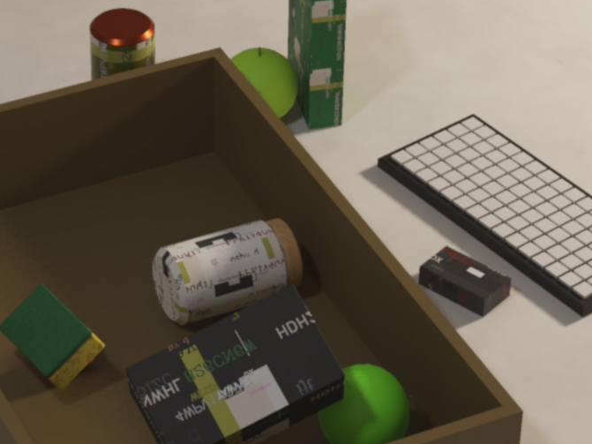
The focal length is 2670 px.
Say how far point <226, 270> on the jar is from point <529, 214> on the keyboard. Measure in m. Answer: Approximately 0.34 m.
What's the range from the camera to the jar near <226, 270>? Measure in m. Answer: Roughly 2.47 m.
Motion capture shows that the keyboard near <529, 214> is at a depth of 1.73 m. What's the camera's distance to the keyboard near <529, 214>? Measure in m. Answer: 1.73 m.
